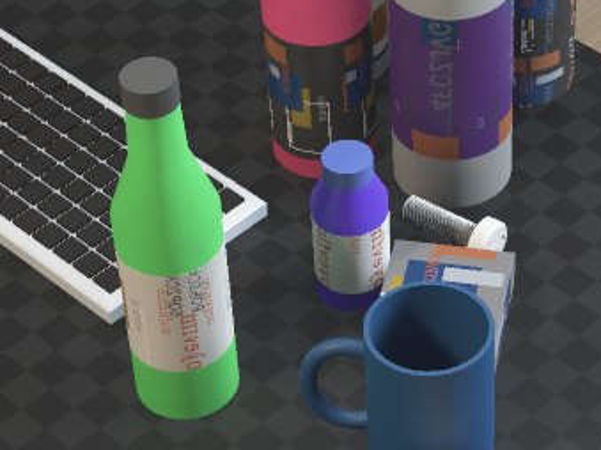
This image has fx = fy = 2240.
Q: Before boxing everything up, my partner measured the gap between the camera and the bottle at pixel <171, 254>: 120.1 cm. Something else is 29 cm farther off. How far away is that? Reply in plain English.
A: That would be 149.1 cm.
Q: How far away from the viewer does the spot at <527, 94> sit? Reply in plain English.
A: 145.9 cm.
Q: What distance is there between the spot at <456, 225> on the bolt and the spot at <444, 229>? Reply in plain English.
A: It comes to 0.9 cm.
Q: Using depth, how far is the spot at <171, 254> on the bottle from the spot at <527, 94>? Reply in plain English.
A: 35.2 cm
